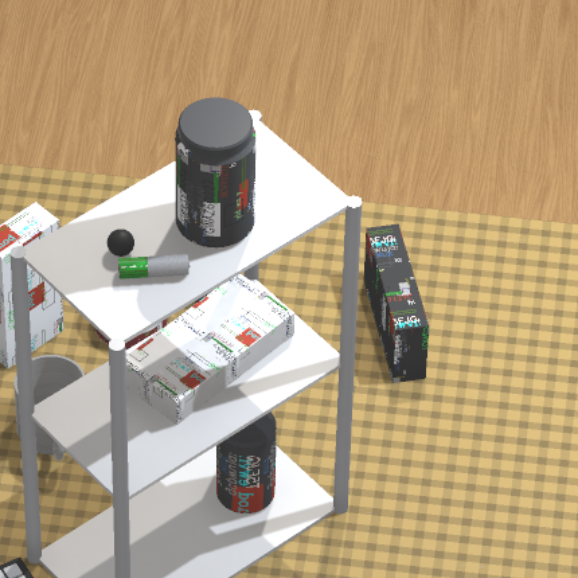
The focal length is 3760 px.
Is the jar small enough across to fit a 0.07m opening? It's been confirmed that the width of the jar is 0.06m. Yes.
